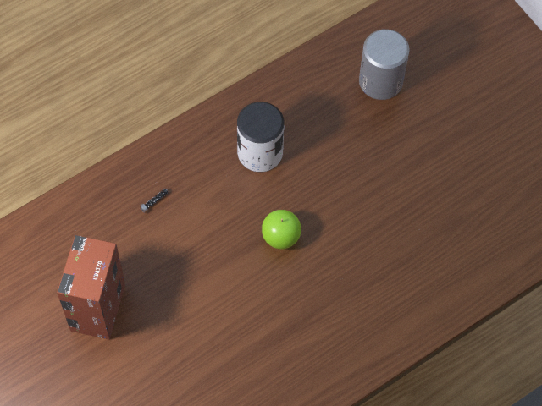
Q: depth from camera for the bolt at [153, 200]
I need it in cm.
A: 224 centimeters
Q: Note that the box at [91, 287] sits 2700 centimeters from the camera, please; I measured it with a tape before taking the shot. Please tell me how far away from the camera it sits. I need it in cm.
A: Roughly 201 centimeters. The 2700 centimeters figure must have the wrong number or unit.
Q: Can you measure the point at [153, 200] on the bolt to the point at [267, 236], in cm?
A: 20 centimeters
